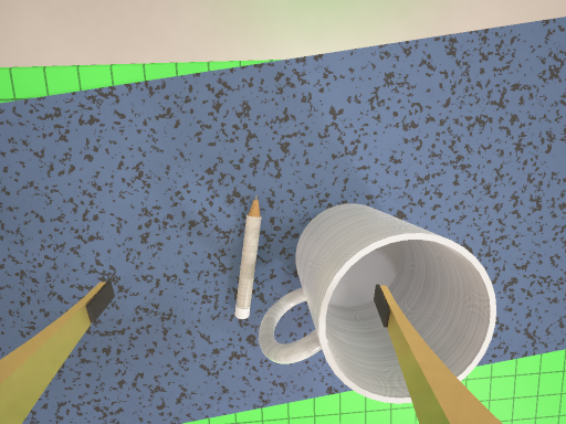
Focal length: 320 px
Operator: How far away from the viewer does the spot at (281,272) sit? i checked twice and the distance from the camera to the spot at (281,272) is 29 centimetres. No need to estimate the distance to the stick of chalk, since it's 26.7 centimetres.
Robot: 29 centimetres
